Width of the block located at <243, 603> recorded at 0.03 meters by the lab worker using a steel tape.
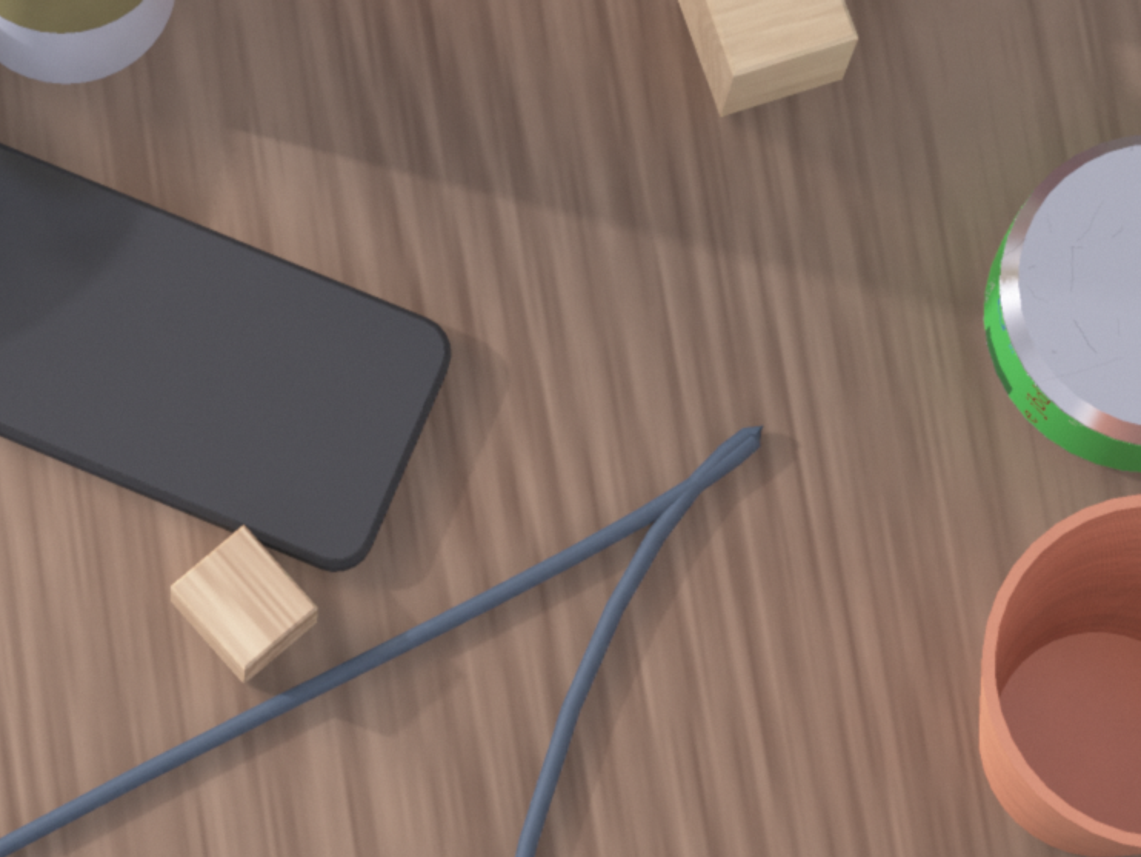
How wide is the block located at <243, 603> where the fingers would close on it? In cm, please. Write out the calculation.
True size ≈ 3.0 cm (as stated)
No estimate is needed, so the answer is 3.0 cm.
